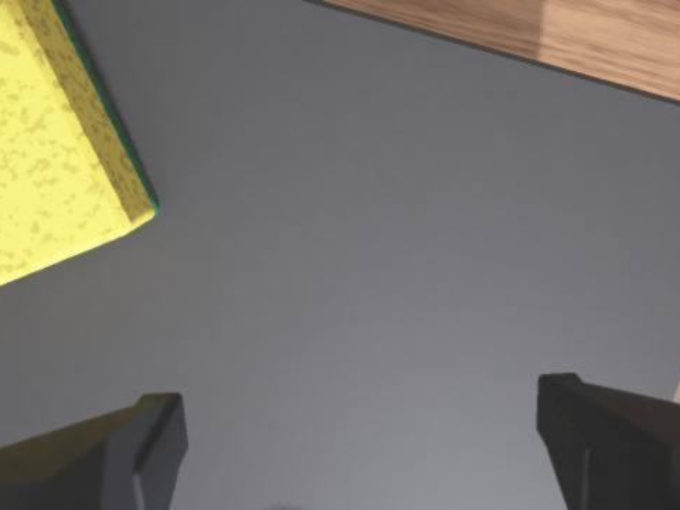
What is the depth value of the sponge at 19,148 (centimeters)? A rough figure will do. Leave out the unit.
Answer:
15
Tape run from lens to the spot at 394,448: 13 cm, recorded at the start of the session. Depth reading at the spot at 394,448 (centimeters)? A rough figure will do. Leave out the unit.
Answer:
13
